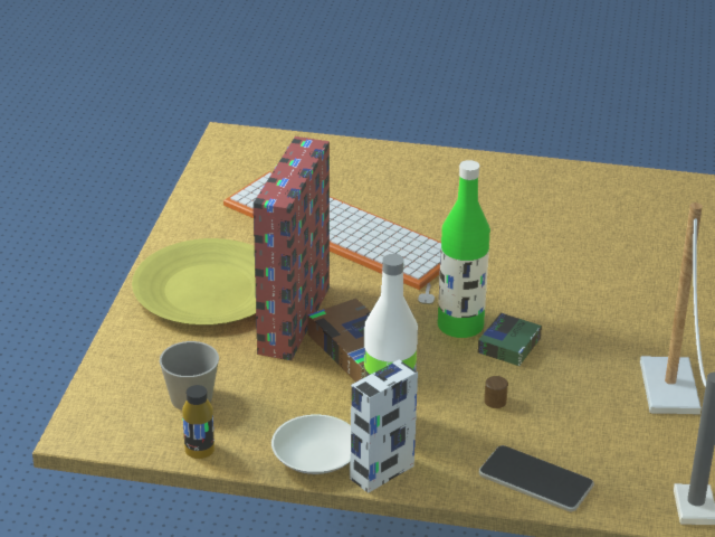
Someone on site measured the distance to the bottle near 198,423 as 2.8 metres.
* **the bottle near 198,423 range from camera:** 2.8 metres
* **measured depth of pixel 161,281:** 3.3 metres
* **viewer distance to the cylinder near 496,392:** 2.9 metres
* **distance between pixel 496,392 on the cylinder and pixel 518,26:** 3.5 metres
